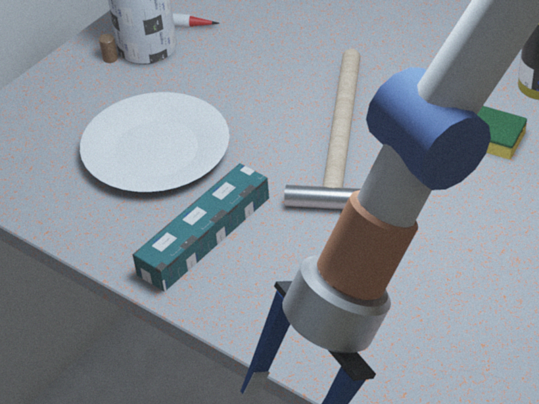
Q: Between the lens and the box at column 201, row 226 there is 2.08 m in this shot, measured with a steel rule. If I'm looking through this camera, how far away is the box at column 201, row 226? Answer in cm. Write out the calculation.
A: Distance = 208.0 cm (given)
So the depth is 208.0 cm.
